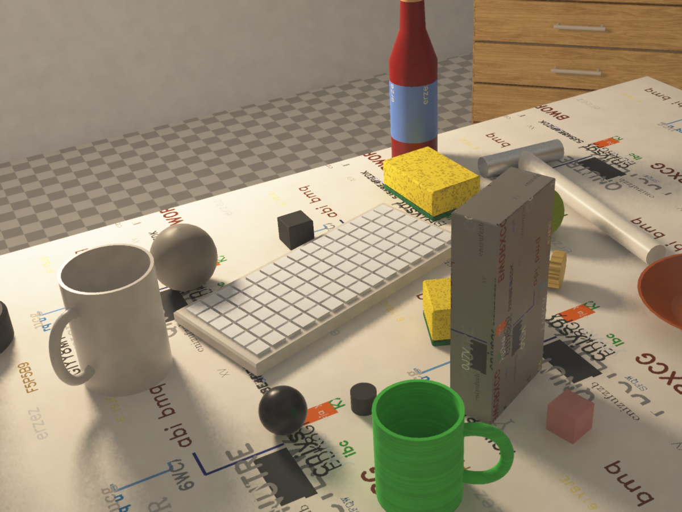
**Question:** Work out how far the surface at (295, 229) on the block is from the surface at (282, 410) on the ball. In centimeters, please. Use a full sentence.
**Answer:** The 3D distance between the surface at (295, 229) on the block and the surface at (282, 410) on the ball comes to 31.1 cm.

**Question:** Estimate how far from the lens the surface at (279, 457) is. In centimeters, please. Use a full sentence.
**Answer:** The distance from the camera to the surface at (279, 457) is 76 cm.

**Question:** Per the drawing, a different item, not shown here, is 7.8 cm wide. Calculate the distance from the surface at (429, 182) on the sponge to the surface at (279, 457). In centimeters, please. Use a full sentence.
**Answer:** Measured point to point, the surface at (429, 182) on the sponge and the surface at (279, 457) are 43.2 cm apart.

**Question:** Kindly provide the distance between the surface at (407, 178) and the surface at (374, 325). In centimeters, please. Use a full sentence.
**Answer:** The surface at (407, 178) and the surface at (374, 325) are 24.9 cm apart.

